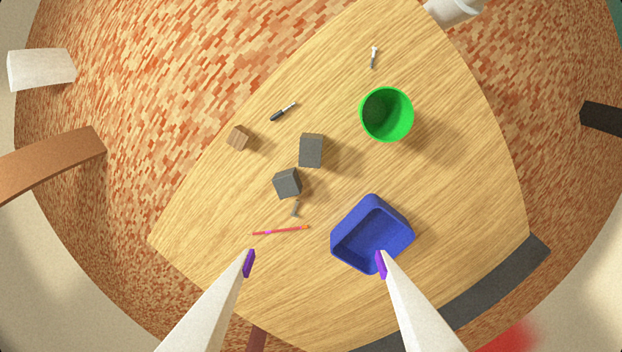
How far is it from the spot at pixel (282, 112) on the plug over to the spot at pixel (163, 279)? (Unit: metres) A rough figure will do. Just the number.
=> 2.35
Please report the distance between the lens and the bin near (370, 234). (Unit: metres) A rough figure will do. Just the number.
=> 0.48
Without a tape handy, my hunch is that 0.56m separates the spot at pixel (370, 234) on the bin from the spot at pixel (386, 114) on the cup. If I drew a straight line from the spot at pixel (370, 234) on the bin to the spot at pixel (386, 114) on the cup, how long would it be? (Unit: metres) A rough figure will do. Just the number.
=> 0.26
